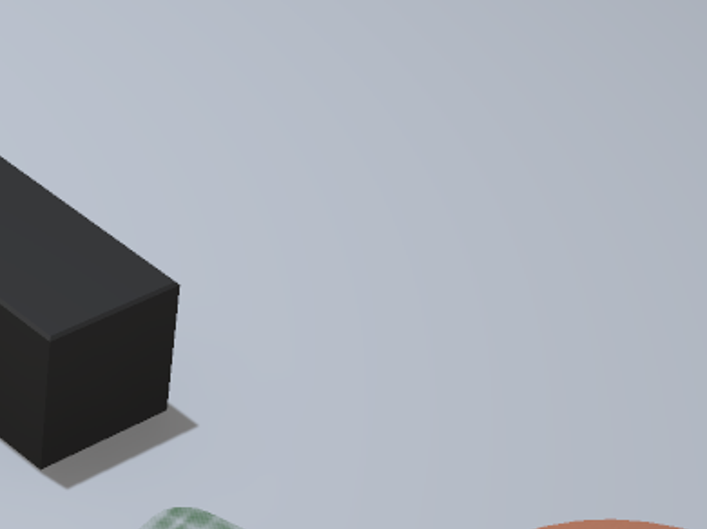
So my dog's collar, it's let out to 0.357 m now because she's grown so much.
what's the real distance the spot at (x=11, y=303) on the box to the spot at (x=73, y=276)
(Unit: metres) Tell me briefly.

I'd say 0.019 m.

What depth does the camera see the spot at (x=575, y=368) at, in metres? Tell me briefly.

The spot at (x=575, y=368) sits about 0.719 m away.

